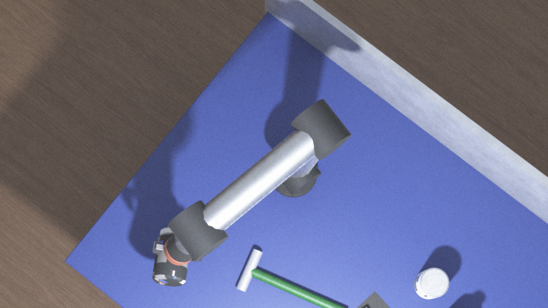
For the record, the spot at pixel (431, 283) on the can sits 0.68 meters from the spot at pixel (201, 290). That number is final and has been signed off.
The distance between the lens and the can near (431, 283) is 3.19 meters.
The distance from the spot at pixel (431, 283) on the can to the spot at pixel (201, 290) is 0.68 meters.
